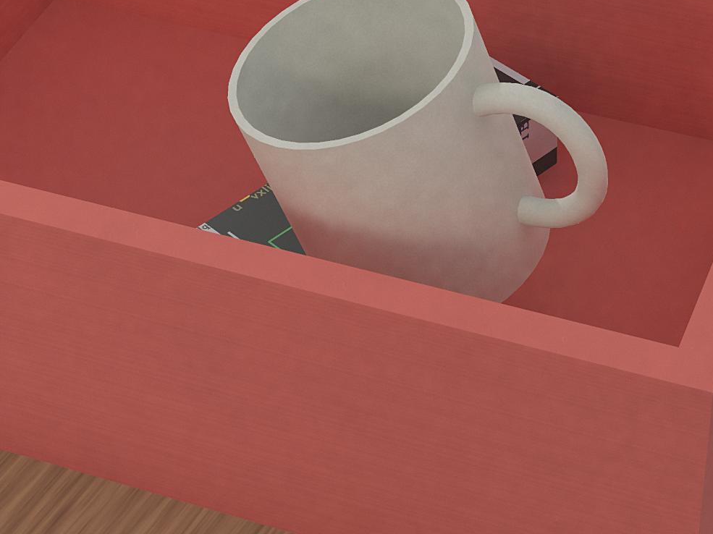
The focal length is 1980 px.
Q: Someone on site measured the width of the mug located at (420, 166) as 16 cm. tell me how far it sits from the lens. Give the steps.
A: True span = 16.0 cm (given)
Edge pixels: (277, 15), (530, 274)
Span in the image = √((530 − 277)² + (274 − 15)²) = 362 px
Depth = focal length × true span / span in the image = 1980 × 16.0 / 362 = 87.5 cm
